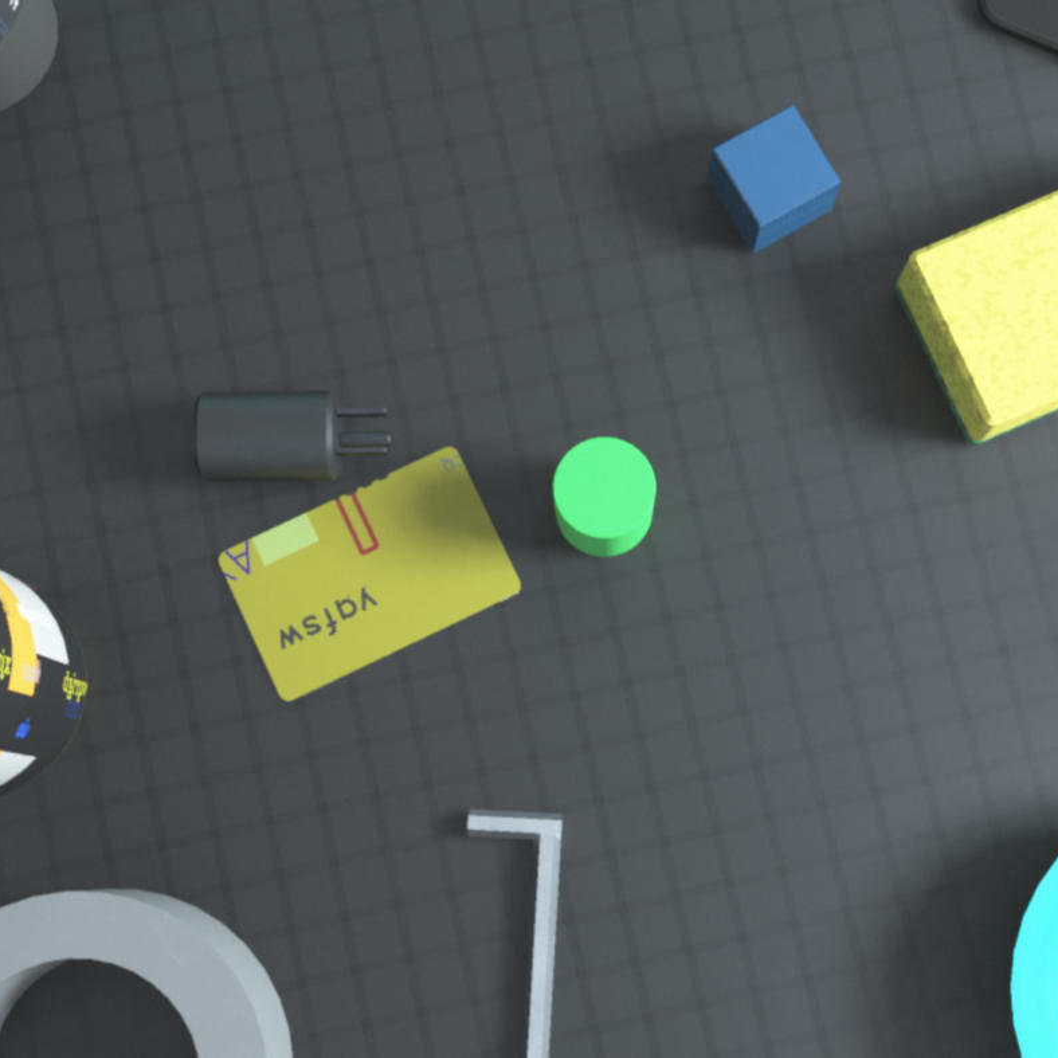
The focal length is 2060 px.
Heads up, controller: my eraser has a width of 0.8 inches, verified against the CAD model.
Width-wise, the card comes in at 2 inches.
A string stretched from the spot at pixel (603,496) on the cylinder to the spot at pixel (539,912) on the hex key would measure 5 inches.
